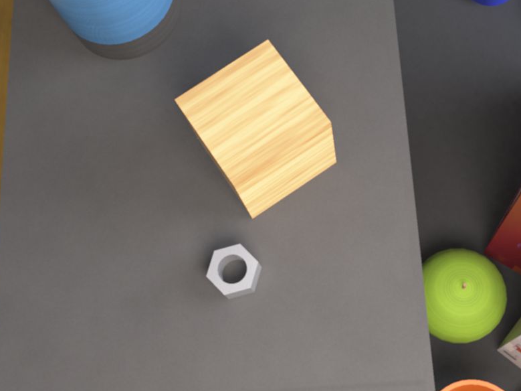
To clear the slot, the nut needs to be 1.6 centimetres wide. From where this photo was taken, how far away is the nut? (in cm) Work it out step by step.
True size ≈ 2.4 cm
Edge pixels: (214, 251), (253, 291)
Size in the image = √((253 − 214)² + (291 − 251)²) = 56 px
Focal length ≈ 730 px
Depth = focal length × true size / size in the image = 730 × 2.4 / 56 = 31.3 cm
